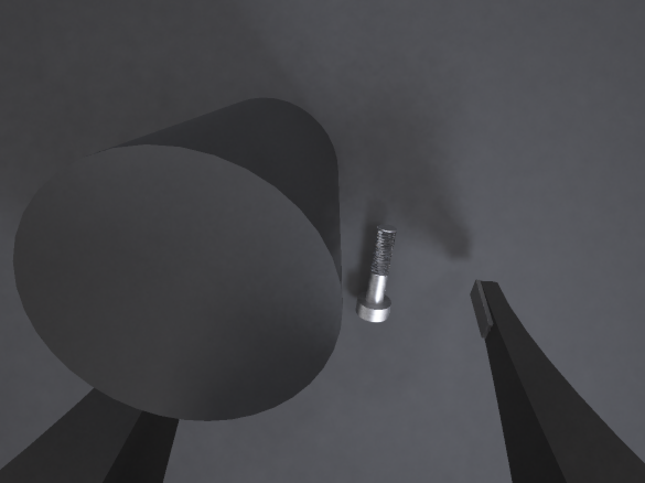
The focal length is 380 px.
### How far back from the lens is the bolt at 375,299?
approx. 4.8 in

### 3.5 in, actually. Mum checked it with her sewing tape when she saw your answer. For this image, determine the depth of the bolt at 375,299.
3.5 in

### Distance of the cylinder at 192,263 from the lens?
approx. 1.3 in

